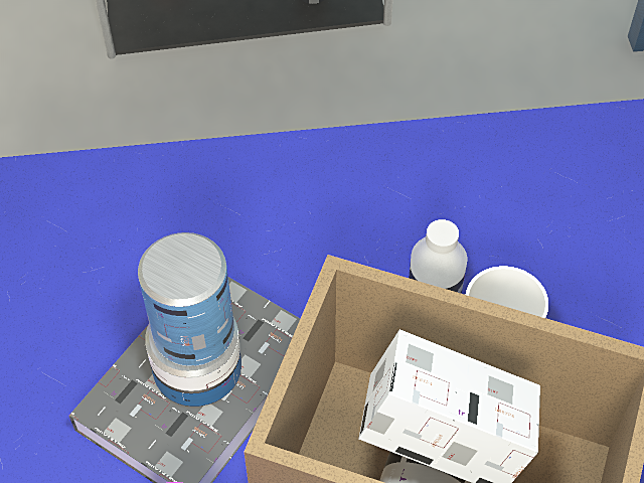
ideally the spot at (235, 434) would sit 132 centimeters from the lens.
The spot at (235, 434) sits 108.2 centimeters from the camera.
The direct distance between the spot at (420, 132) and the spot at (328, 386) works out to 34.3 centimeters.
